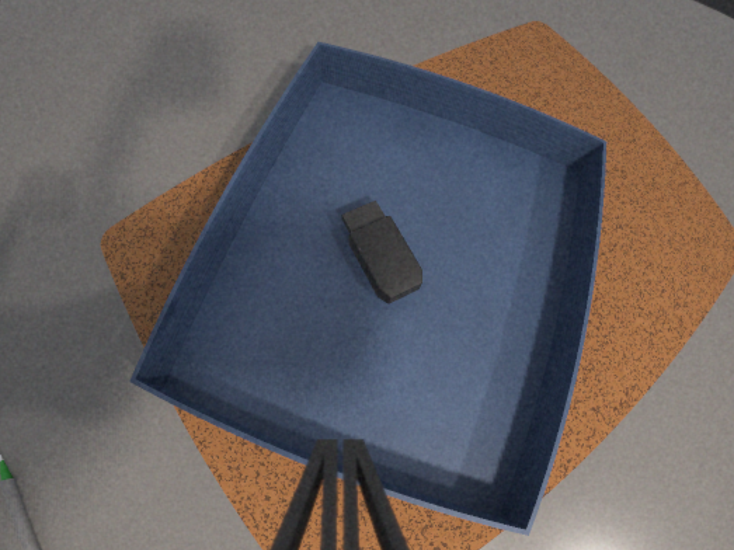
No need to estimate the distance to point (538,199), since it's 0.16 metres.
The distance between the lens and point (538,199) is 0.16 metres.
